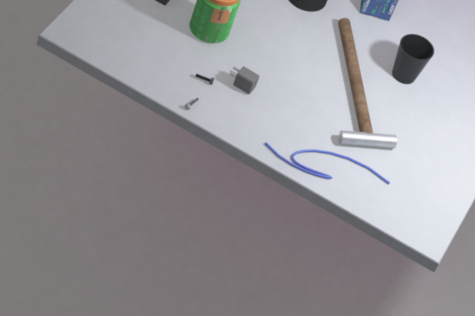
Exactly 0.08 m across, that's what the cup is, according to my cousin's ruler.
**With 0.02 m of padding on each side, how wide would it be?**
0.12 m

